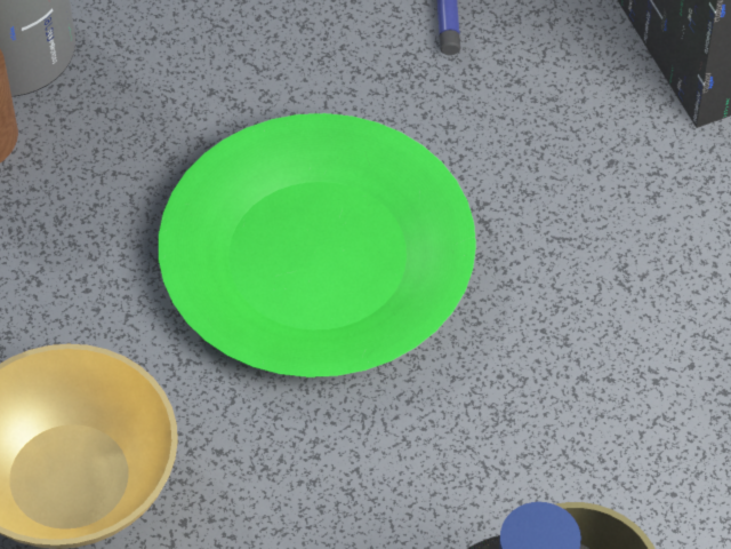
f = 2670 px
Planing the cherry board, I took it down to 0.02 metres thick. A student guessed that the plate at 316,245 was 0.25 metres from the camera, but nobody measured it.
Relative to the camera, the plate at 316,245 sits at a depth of 1.44 metres.
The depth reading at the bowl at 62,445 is 1.37 metres.
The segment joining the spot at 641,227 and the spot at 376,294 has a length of 0.15 metres.
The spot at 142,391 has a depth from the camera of 1.36 metres.
